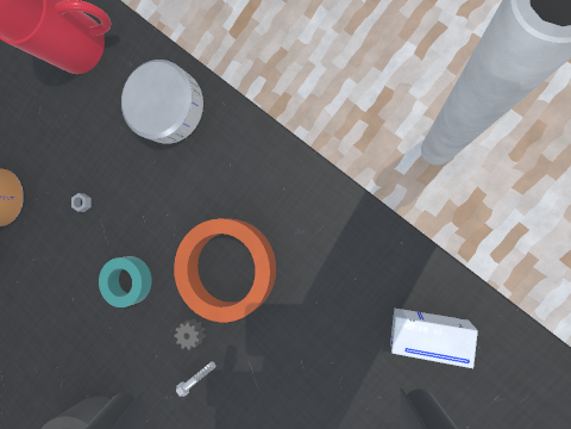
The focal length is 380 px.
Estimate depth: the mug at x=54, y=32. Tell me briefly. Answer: The camera is separated from the mug at x=54, y=32 by 395 mm.
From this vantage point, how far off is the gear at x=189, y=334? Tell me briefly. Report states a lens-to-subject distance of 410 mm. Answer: The distance between the lens and the gear at x=189, y=334 is 410 mm.
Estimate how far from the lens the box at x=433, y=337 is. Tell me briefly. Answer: The camera is separated from the box at x=433, y=337 by 331 mm.
